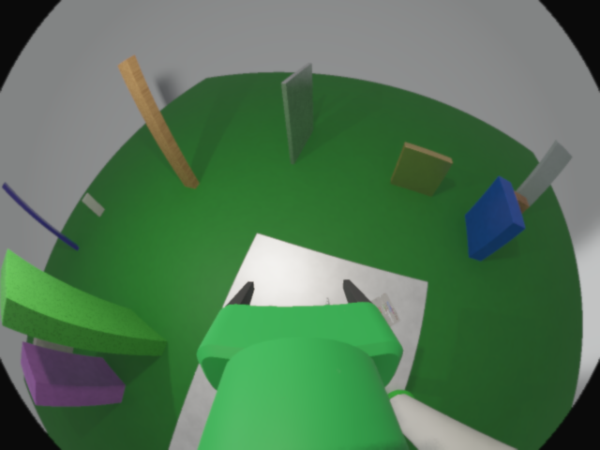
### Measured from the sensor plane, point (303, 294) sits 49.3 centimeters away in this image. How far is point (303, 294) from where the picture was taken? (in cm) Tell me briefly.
The answer is 49.3 cm.

